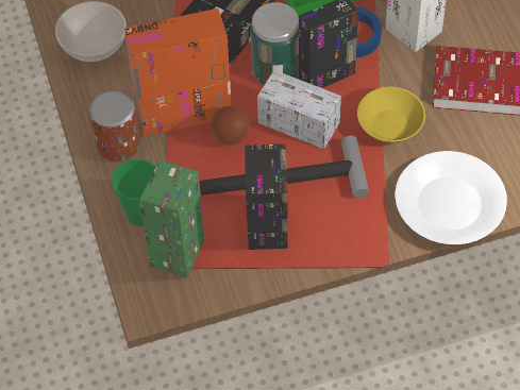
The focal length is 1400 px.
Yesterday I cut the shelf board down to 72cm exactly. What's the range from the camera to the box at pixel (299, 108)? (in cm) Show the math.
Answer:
Physical size ≈ 14.4 cm
Endpoints: (259, 93), (338, 124)
Size in pixels = √((338 − 259)² + (124 − 93)²) = 85 px
Depth = focal length × physical size ÷ size in pixels = 1400 × 14.4 ÷ 85 = 237.2 cm
